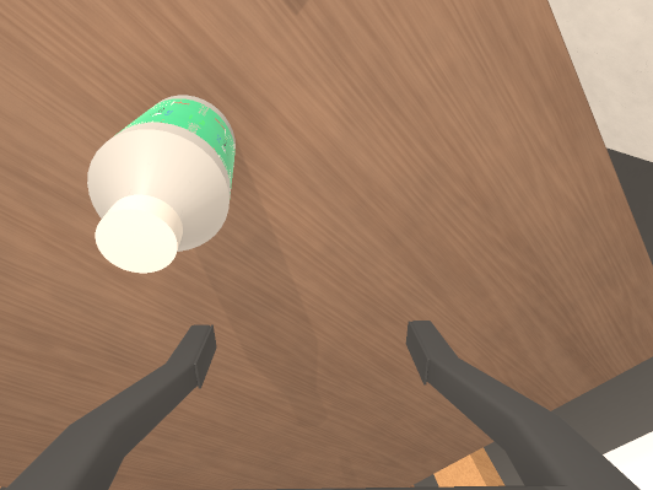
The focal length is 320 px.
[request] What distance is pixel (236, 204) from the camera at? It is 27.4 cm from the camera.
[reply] The camera sees pixel (236, 204) at a depth of 27.4 cm.
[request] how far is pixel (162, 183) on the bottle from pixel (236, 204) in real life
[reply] Pixel (162, 183) on the bottle and pixel (236, 204) are 14 cm apart.
